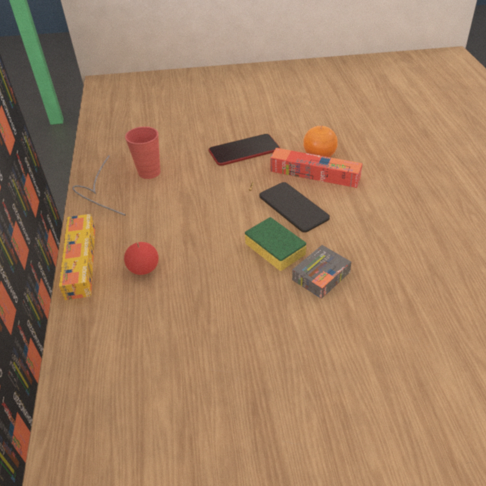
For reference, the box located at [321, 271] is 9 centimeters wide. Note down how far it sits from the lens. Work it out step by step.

Real size ≈ 9.0 cm, as given
Endpoints: (303, 287), (338, 254)
Size in the image = √((338 − 303)² + (287 − 254)²) = 48 px
Focal length ≈ 540 px
Depth = focal length × real size ÷ size in the image = 540 × 9.0 ÷ 48 = 101.2 cm
